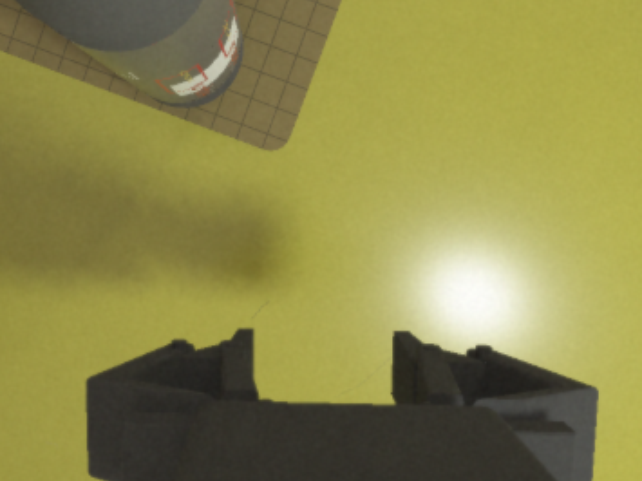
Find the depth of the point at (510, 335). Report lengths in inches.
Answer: 10.5 inches.
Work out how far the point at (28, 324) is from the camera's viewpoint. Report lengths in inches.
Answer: 9.8 inches.
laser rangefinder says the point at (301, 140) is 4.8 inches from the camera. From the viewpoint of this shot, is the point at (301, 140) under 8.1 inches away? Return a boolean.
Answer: True
